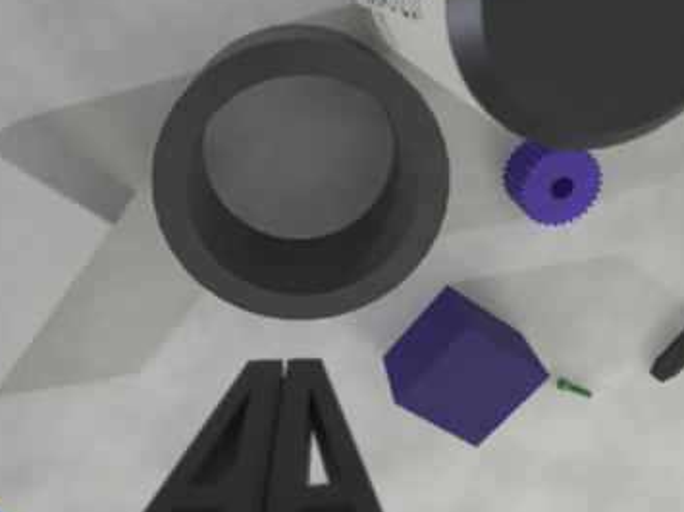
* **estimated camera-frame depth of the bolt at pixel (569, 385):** 29.2 centimeters
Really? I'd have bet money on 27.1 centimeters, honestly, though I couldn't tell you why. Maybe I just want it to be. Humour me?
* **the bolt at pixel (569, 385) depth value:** 29.2 centimeters
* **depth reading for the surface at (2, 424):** 27.6 centimeters
